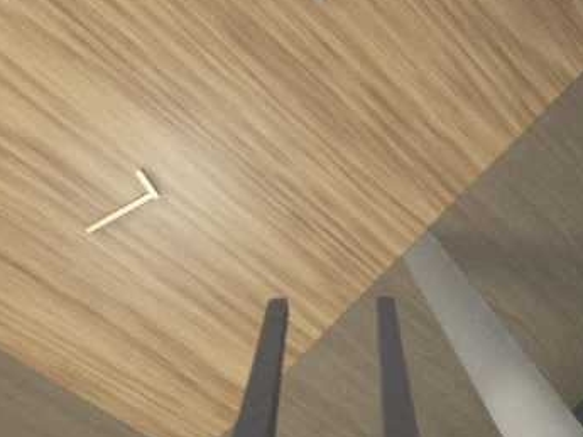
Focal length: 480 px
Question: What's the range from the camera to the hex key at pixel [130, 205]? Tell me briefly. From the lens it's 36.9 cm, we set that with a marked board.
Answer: The answer is 36.9 cm.

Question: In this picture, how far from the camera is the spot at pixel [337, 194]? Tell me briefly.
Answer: 37.4 cm.

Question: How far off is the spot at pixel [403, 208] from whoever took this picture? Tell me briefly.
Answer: Depth: 37.9 cm.

